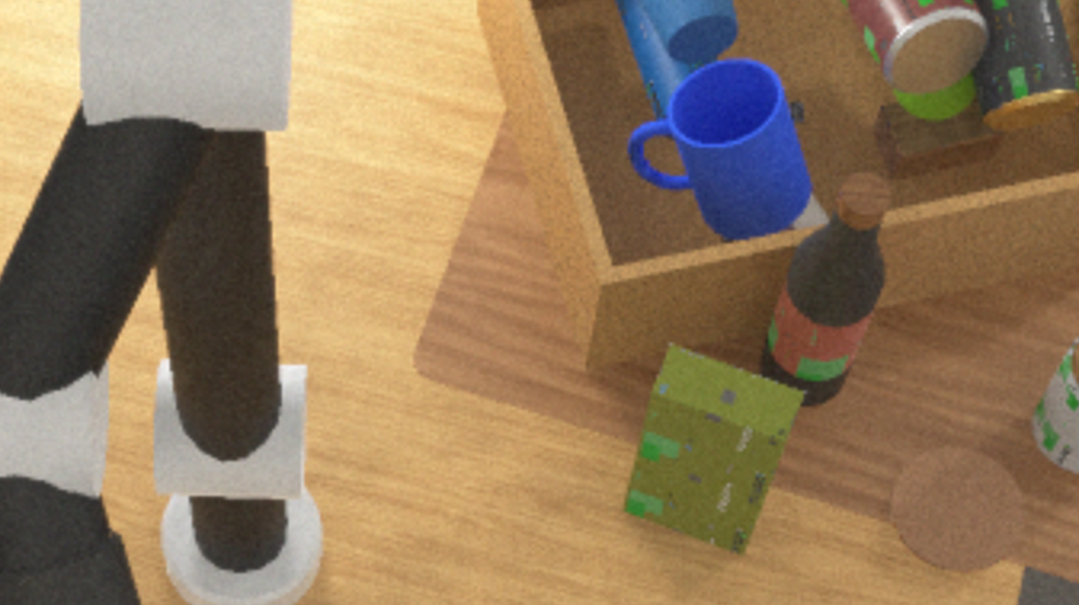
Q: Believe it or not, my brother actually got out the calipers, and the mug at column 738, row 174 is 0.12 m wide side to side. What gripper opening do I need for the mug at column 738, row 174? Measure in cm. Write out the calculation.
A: Physical size = 12.0 cm (your figure)
So the width is 12.0 cm.
